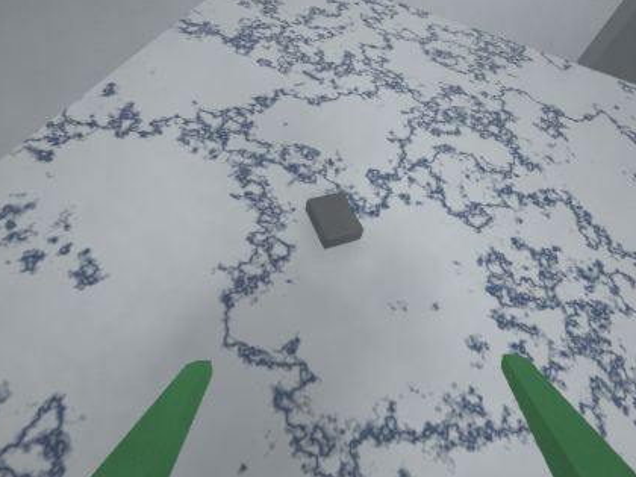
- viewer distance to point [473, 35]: 409 mm.
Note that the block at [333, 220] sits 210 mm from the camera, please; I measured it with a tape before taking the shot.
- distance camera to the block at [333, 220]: 210 mm.
